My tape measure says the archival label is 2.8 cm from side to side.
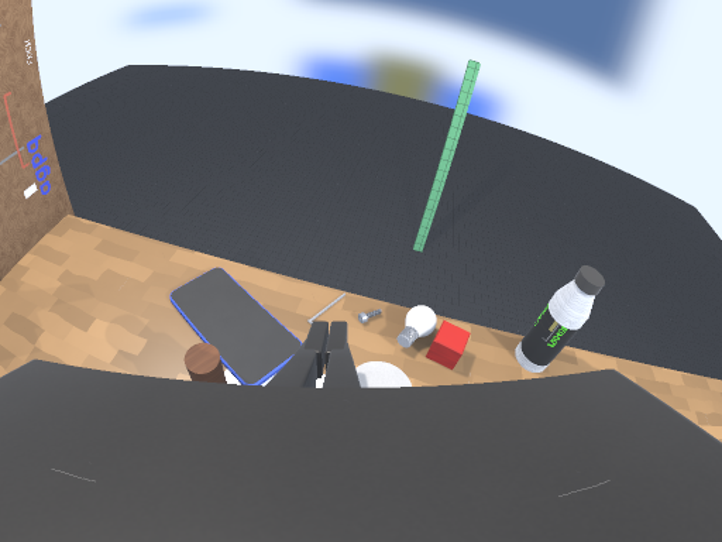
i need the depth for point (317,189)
230.3 cm
